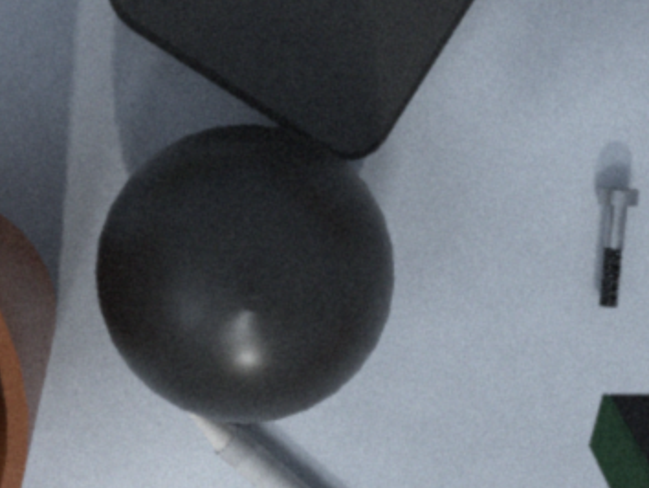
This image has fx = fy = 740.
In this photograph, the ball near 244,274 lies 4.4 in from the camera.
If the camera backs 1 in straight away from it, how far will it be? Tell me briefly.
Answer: It works out to 5.4 in.
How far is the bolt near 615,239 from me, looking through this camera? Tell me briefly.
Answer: 6.7 in.
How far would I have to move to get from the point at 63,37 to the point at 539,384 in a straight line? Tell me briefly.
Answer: Straight line: 5.3 in.
